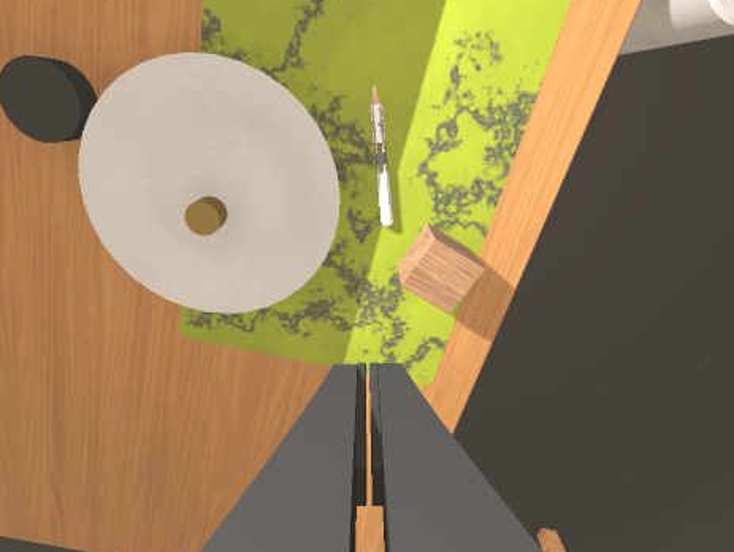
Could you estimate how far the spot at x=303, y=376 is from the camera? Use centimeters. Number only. 42
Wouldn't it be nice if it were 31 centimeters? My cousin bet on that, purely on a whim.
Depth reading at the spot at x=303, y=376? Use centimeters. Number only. 42
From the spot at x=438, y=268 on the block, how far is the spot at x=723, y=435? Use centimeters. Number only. 172
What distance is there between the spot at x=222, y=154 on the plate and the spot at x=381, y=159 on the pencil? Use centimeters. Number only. 13
